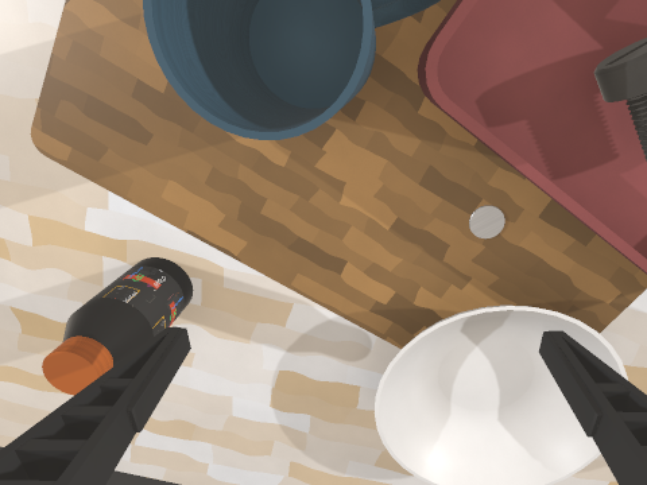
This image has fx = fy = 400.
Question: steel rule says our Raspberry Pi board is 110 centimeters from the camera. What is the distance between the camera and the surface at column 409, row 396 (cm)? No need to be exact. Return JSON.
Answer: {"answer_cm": 31}

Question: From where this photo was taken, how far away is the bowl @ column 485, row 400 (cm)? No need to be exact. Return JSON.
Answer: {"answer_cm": 32}

